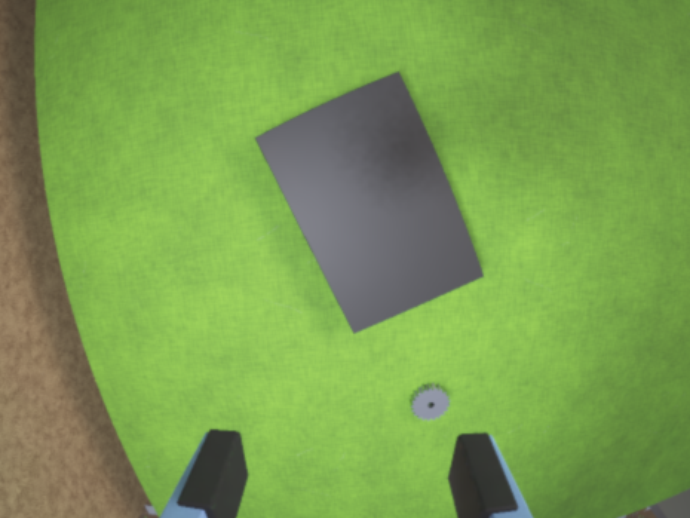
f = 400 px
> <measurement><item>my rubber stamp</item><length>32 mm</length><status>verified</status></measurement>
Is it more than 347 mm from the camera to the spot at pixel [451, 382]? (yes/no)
yes
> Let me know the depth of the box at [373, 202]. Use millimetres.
About 341 mm.
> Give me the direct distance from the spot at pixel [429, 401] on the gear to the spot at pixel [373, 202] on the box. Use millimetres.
Looks like 222 mm.
